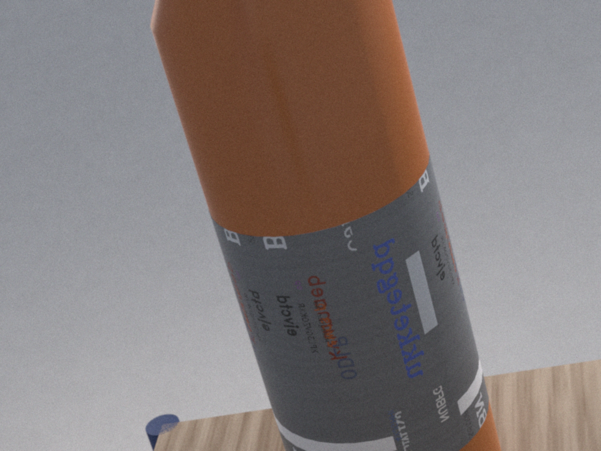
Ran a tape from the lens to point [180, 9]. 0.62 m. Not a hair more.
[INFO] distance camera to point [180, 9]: 0.62 m
